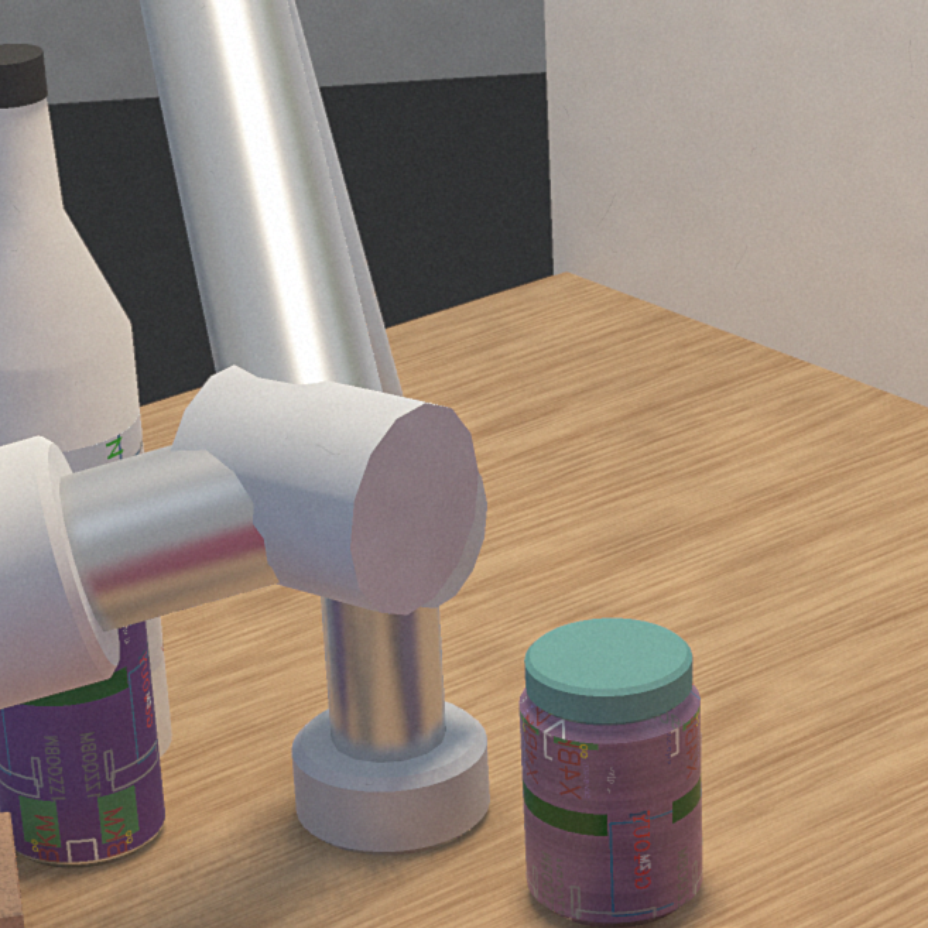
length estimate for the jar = 115 millimeters
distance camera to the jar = 1132 millimeters
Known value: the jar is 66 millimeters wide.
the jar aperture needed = 66 millimeters
